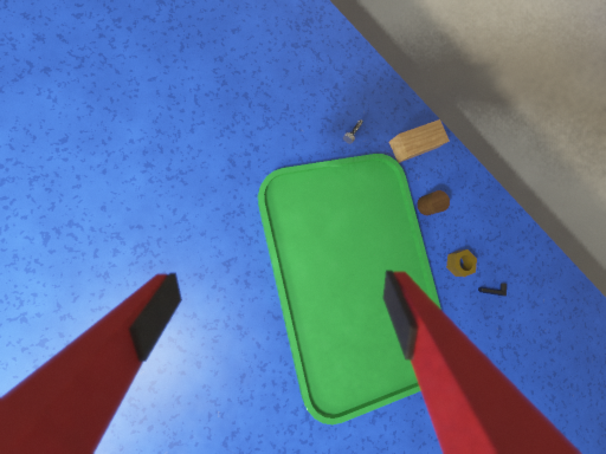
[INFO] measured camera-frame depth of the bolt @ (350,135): 0.399m
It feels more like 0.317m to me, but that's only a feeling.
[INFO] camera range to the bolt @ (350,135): 0.399m
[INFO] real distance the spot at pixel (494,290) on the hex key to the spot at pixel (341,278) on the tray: 0.221m
